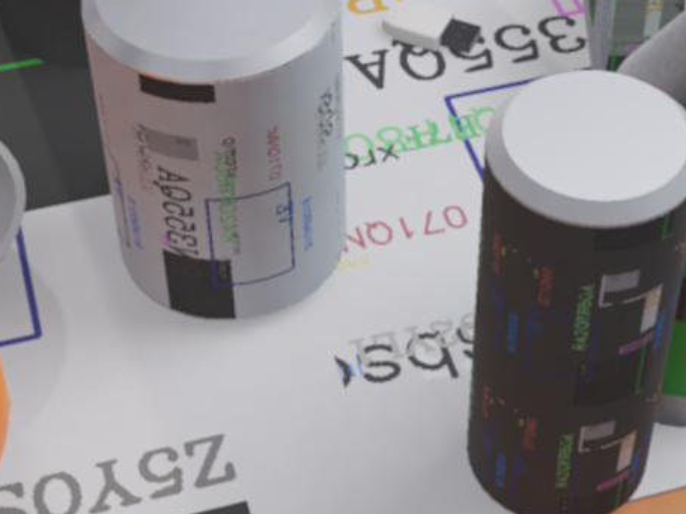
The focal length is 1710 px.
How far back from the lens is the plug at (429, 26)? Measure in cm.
62.9 centimetres
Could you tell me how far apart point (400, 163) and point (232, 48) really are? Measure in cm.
13.6 centimetres
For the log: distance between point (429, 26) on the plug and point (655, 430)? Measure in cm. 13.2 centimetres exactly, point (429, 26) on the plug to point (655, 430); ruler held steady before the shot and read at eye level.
13.2 centimetres
